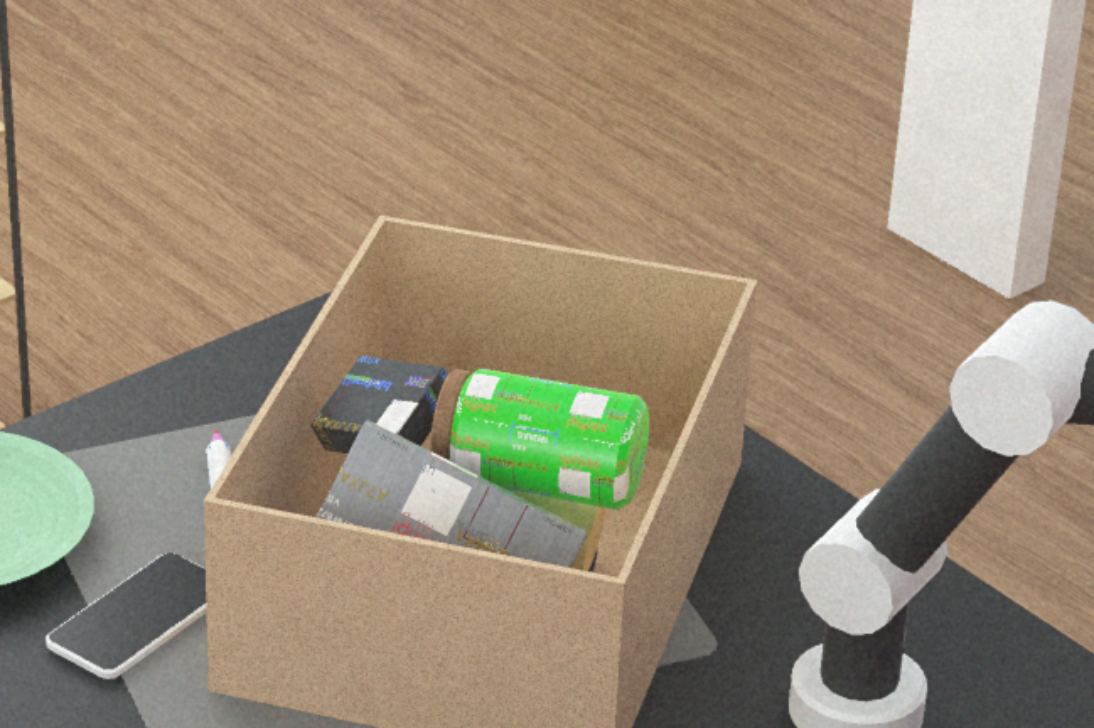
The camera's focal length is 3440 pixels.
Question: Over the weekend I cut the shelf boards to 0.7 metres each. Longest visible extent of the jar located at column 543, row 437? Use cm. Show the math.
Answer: Depth: about 245.2 cm
Edges: (433, 417), (644, 456)
Size in the image = sqrt((644 - 433)^2 + (456 - 417)^2) = 215 px
Real size = depth * size in the image / focal length = 245.2 * 215 / 3440 = 15.3 cm
